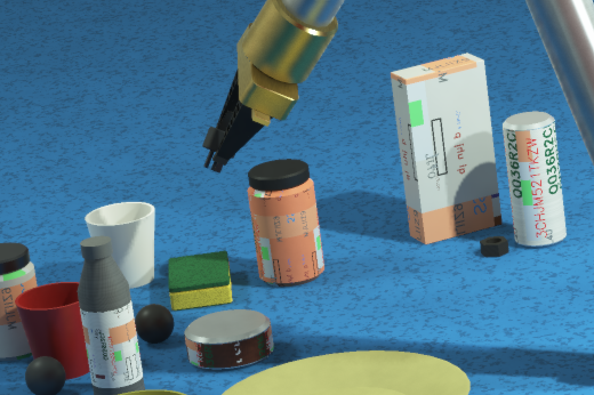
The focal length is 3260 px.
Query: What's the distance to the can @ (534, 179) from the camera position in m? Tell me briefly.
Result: The camera is separated from the can @ (534, 179) by 3.3 m.
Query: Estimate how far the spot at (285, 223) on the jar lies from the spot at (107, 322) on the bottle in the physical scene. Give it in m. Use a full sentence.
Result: Going straight from the spot at (107, 322) on the bottle to the spot at (285, 223) on the jar covers 0.3 m.
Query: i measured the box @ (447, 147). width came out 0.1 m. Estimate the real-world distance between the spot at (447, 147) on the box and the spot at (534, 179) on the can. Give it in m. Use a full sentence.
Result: Measured point to point, the spot at (447, 147) on the box and the spot at (534, 179) on the can are 0.1 m apart.
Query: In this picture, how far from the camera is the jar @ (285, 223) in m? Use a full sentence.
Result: The jar @ (285, 223) has a depth from the camera of 3.4 m.
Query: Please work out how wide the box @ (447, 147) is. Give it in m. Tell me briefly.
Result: The box @ (447, 147) measures 0.1 m across.
